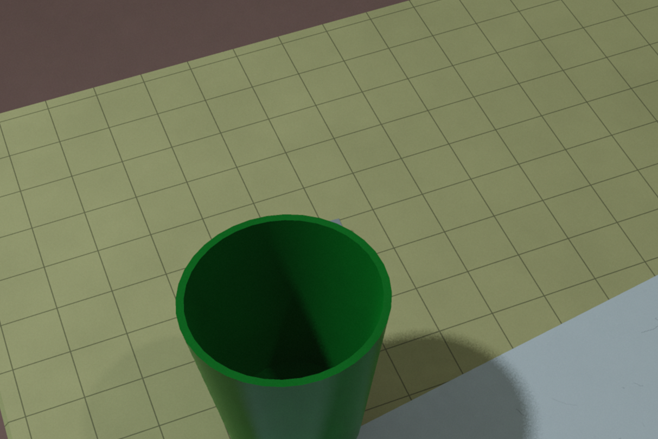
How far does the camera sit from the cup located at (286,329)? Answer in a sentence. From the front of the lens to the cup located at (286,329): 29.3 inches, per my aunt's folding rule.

The depth is 29.3 inches.

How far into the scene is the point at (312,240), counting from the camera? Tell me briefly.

Depth: 27.5 inches.

